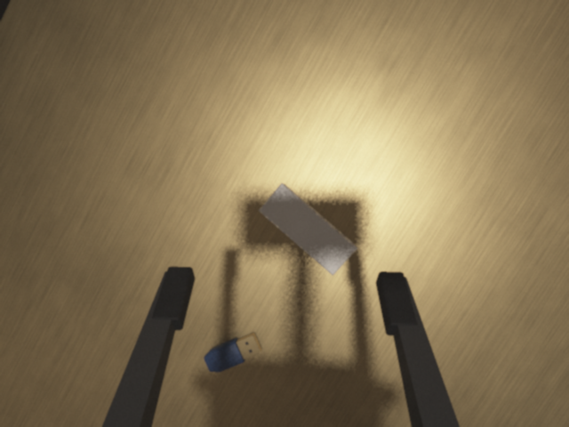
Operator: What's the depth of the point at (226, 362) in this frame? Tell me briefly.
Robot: About 22.4 cm.
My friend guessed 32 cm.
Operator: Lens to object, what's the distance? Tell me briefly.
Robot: Close to 22.4 cm.
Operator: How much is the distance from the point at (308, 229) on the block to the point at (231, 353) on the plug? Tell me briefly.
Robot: That's roughly 9.3 cm.
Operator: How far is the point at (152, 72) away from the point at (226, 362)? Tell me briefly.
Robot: 19.1 cm
